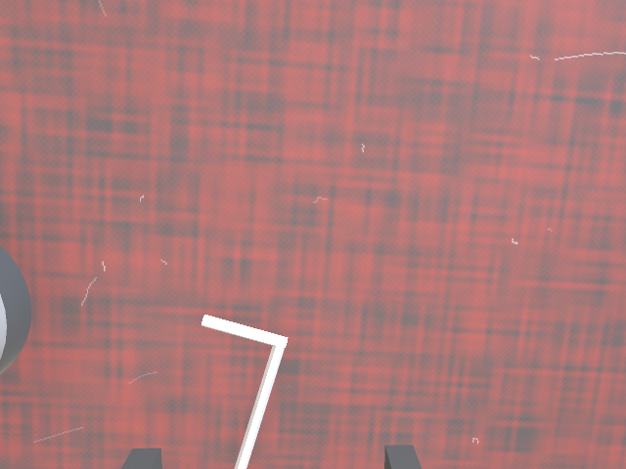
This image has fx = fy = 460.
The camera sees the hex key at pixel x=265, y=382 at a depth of 171 millimeters.
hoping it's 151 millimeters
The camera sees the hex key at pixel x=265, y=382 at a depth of 171 millimeters.
